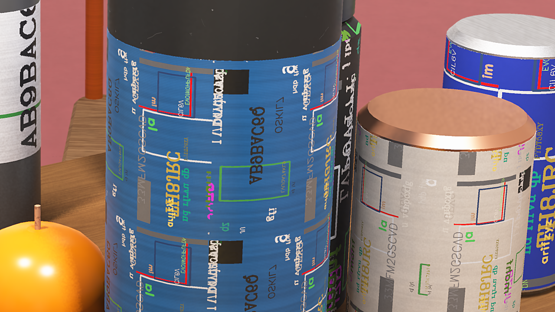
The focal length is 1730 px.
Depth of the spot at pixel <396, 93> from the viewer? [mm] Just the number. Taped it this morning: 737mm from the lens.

737

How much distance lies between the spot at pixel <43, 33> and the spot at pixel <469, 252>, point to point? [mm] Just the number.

4175

